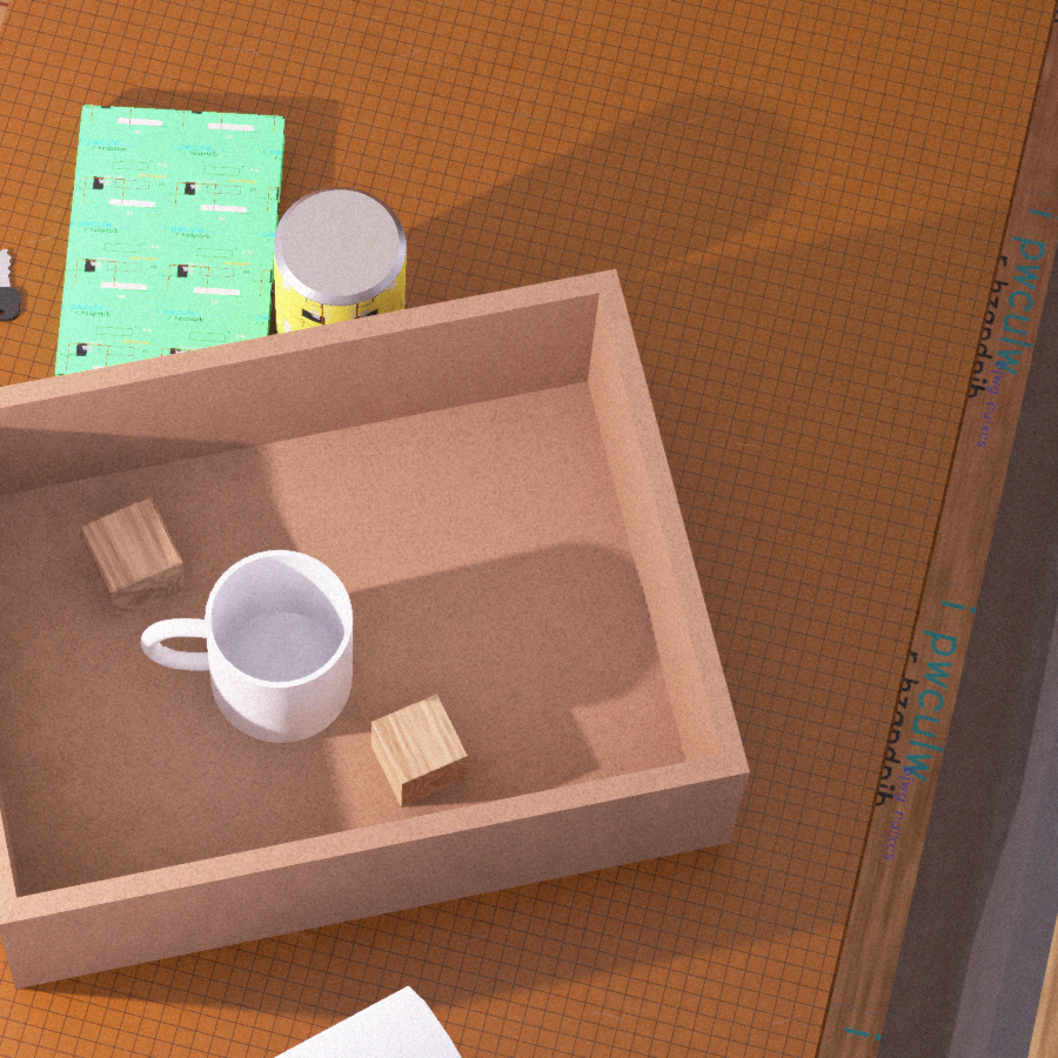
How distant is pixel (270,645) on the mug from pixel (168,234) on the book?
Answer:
~0.26 metres
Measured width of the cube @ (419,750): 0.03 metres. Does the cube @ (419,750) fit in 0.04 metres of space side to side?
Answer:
yes
